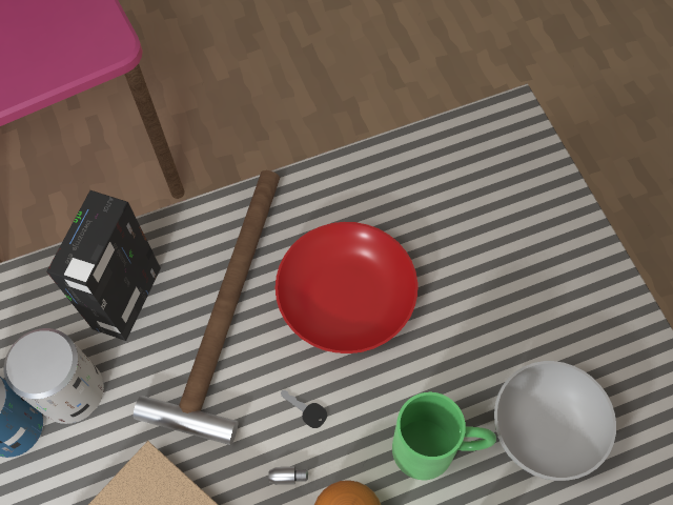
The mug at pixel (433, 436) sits 0.928 m from the camera.
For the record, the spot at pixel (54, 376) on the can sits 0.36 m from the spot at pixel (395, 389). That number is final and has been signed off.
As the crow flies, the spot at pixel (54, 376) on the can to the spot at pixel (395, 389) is 0.36 m.
